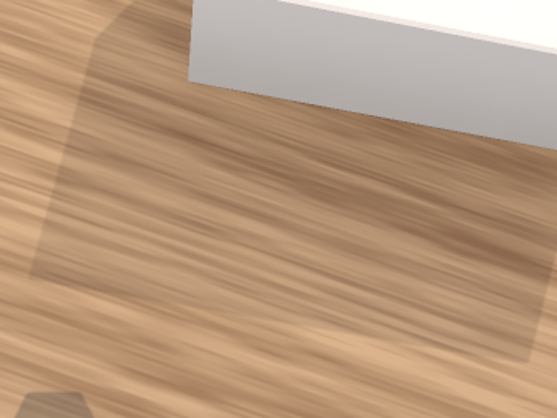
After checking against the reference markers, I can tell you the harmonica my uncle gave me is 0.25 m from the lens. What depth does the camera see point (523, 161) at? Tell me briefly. Roughly 0.208 m from the viewpoint.
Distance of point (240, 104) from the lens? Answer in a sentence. The depth is 0.205 m.
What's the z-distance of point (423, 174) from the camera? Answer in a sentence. That's 0.203 m.
